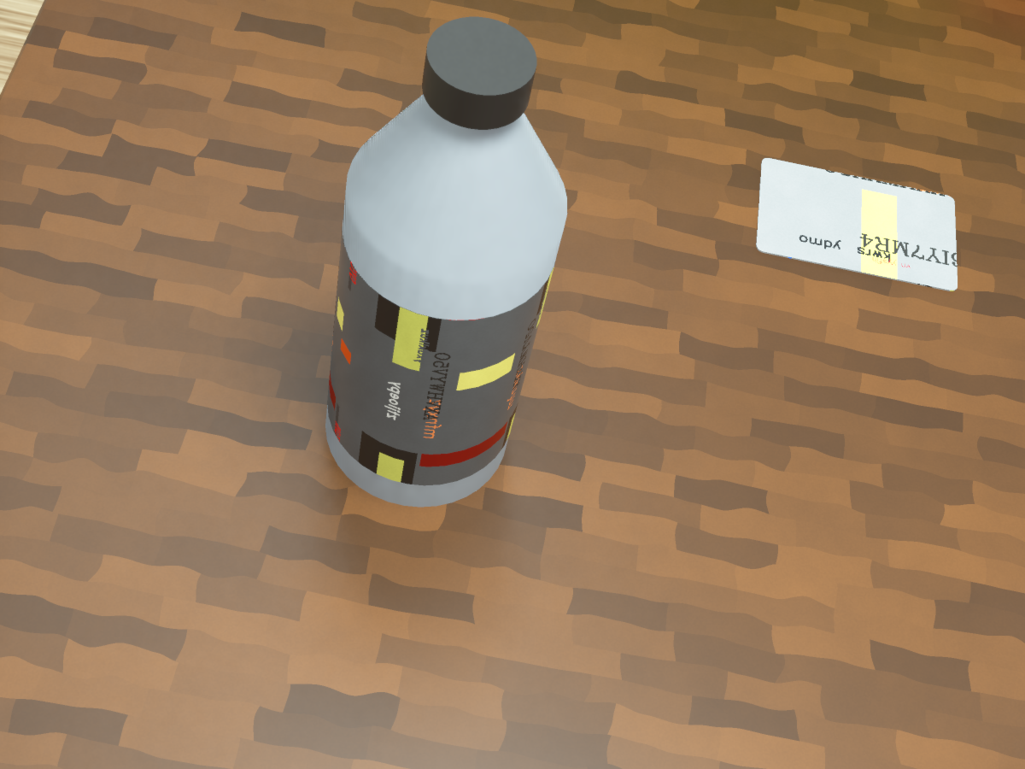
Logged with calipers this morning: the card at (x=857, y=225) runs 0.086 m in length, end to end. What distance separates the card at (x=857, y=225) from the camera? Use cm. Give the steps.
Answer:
True size = 8.6 cm (from the question)
Endpoints: (759, 204), (955, 244)
Size in the image = √((955 - 759)² + (244 - 204)²) = 200 px
Focal length ≈ 1550 px
Distance = focal length × true size / size in the image = 1550 × 8.6 / 200 = 66.7 cm
